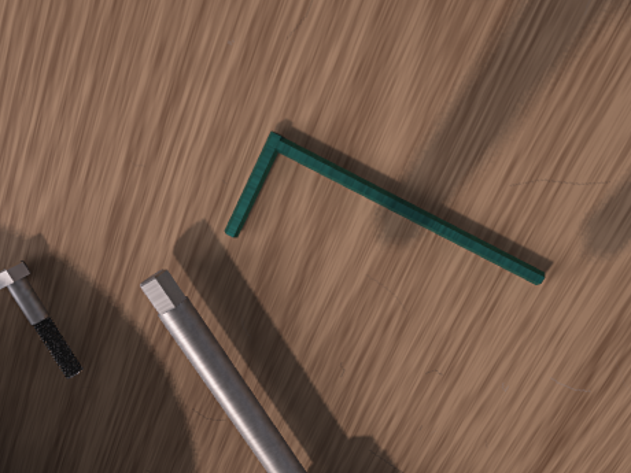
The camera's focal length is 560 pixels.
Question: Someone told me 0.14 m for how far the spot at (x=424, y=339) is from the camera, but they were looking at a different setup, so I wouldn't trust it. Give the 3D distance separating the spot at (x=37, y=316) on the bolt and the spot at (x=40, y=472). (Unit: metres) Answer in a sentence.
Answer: It's about 0.06 m.

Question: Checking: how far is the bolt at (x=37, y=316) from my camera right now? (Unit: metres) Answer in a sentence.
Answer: I'd say 0.16 m.

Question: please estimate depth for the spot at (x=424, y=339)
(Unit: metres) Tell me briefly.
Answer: Maybe 0.16 m.

